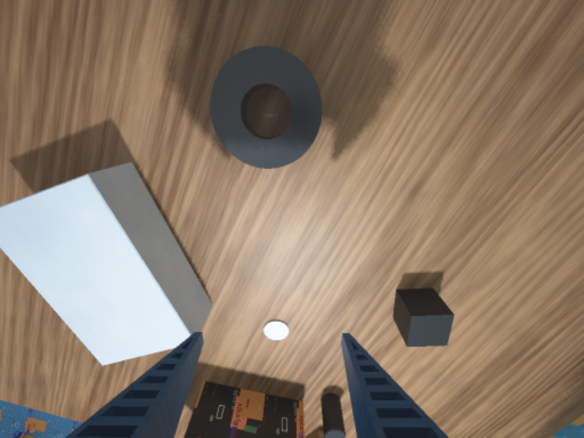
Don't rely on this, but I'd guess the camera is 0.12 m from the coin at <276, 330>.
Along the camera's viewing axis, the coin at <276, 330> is 0.24 m out.
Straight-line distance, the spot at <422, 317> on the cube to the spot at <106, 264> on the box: 0.23 m.
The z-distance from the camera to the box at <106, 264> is 0.17 m.
